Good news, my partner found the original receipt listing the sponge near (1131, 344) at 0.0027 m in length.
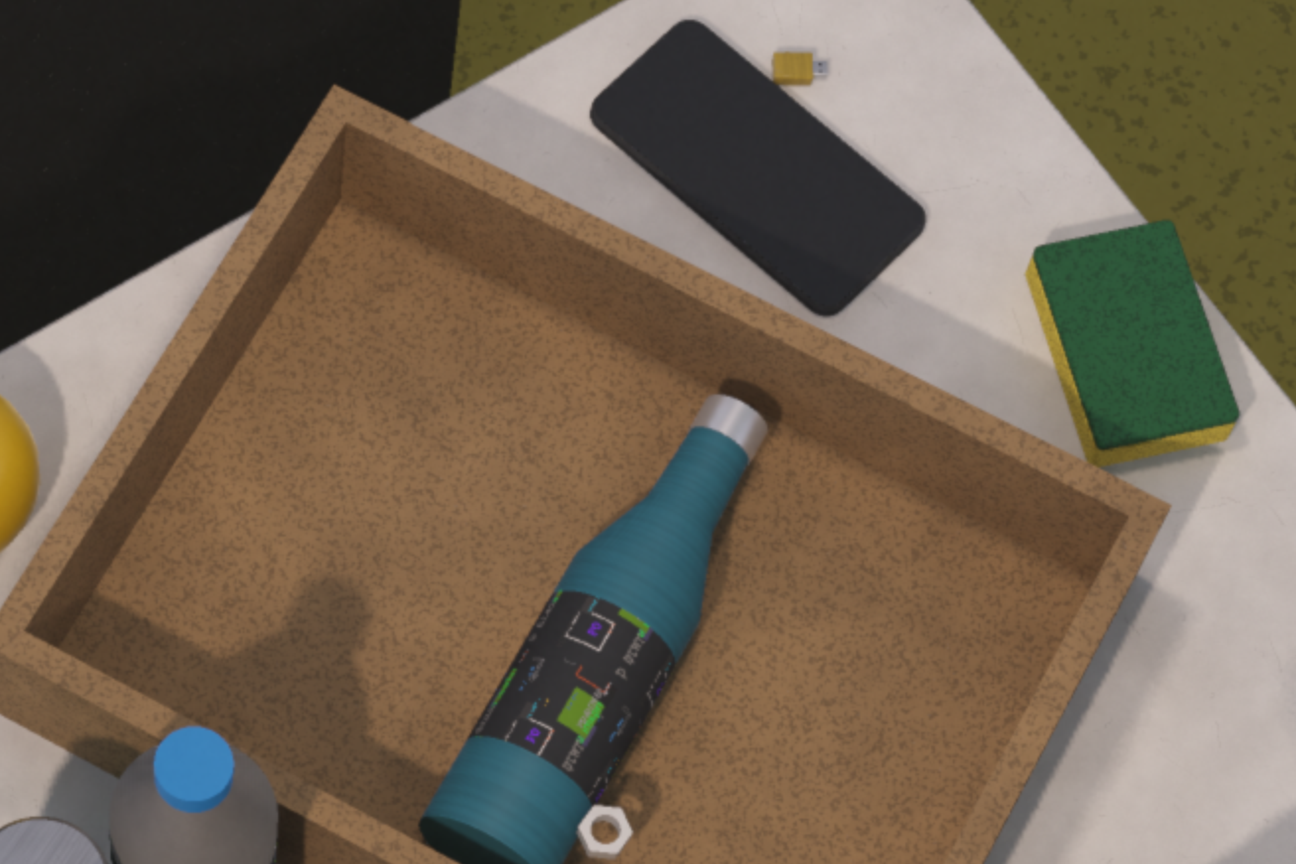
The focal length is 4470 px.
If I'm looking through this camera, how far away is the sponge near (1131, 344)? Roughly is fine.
1.9 m
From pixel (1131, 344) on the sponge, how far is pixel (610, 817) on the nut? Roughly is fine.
0.3 m
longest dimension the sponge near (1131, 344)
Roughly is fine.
I think there's been a mix-up: it looks like 0.1 m, not 0.0027 m.
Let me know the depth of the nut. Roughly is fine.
1.8 m
